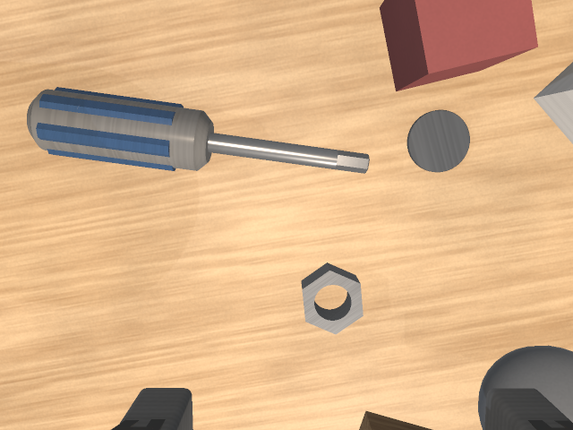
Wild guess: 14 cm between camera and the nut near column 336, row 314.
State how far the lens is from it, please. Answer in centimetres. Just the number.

15

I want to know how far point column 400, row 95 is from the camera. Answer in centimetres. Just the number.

14

